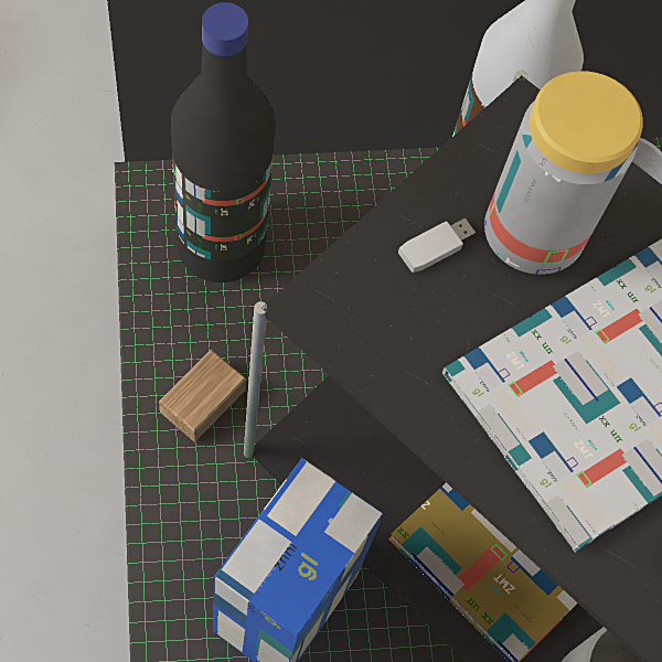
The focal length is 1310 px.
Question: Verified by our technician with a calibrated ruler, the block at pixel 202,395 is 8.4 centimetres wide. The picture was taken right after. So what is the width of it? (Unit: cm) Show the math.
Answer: Real size = 8.4 cm (your figure)
Answer: 8.4 cm
